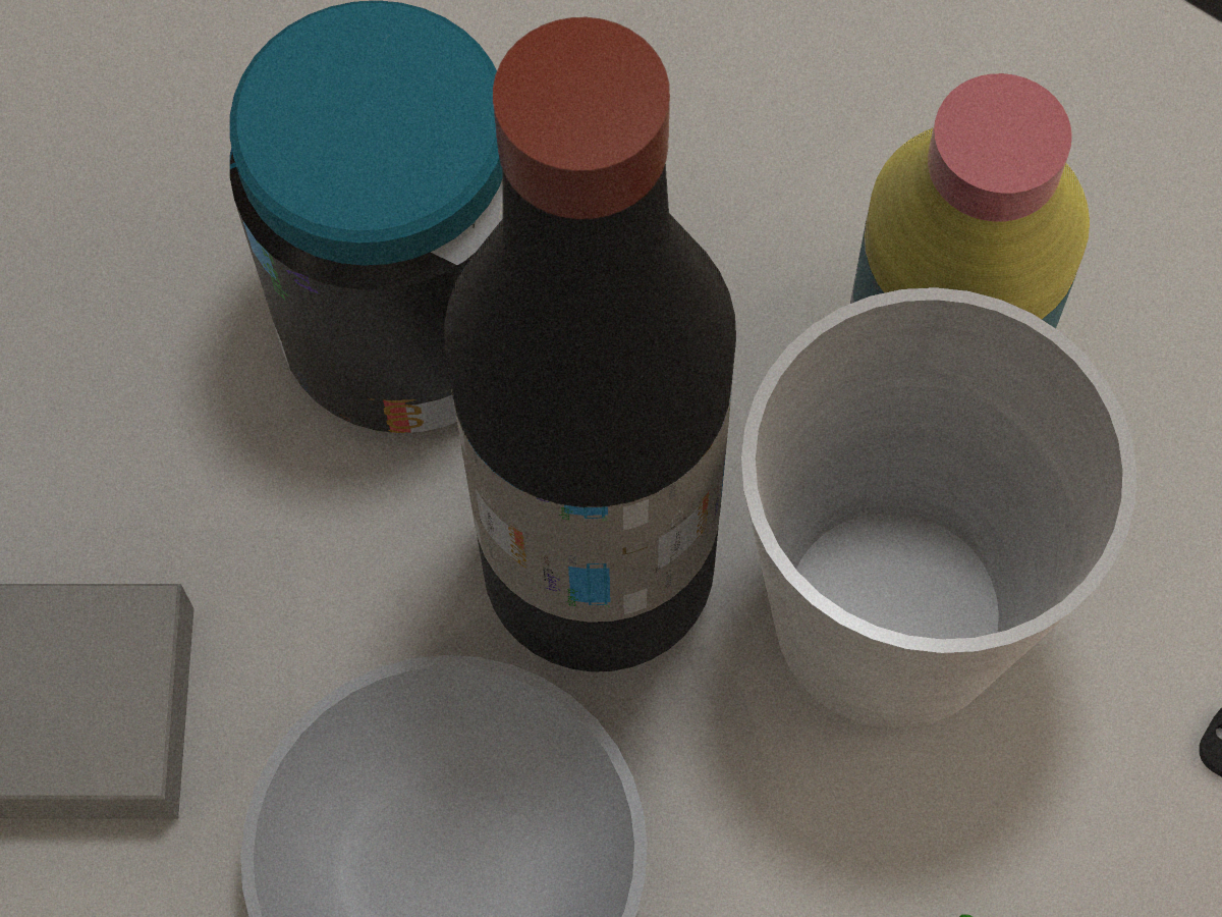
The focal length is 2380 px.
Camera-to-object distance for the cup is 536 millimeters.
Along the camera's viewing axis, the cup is 536 millimeters out.
